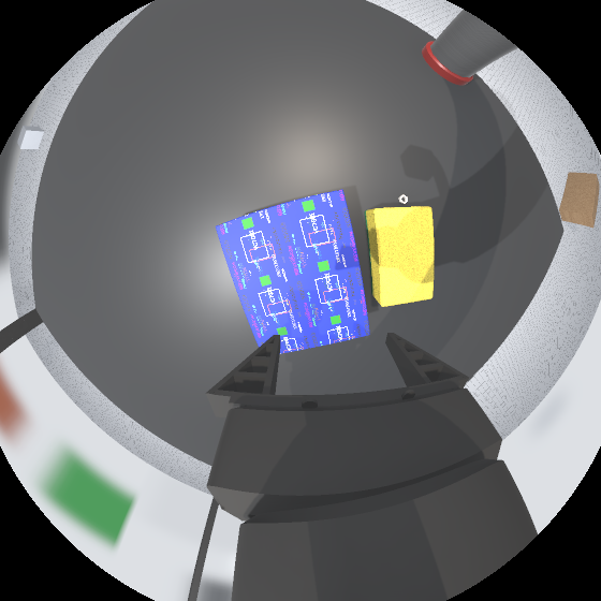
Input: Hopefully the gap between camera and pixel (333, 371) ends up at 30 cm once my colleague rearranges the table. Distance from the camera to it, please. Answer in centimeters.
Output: 30.5 cm
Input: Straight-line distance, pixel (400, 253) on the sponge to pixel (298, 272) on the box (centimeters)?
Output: 10.8 cm
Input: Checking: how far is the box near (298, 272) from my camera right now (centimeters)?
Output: 19.8 cm
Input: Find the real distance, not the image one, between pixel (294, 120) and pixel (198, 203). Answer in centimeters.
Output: 15.6 cm
